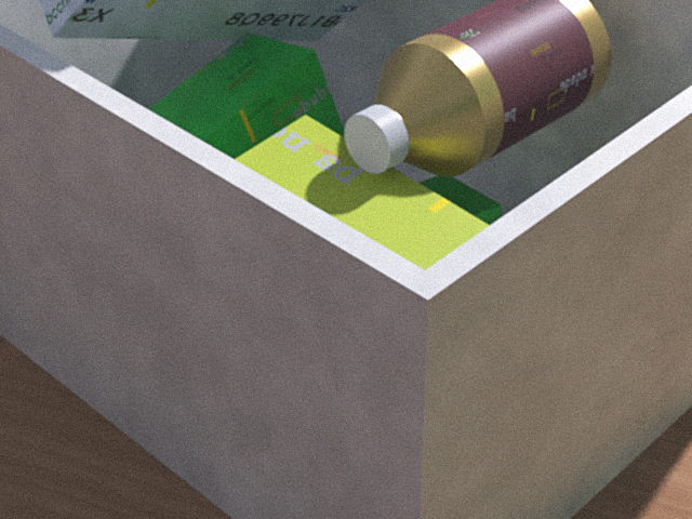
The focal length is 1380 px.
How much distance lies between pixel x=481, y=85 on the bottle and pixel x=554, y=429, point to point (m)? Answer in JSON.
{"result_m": 0.164}
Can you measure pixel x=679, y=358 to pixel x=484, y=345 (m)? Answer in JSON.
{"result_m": 0.207}
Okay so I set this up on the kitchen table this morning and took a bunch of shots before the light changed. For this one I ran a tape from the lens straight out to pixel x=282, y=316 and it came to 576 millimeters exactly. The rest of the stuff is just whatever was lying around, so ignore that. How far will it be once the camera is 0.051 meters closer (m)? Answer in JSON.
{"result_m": 0.525}
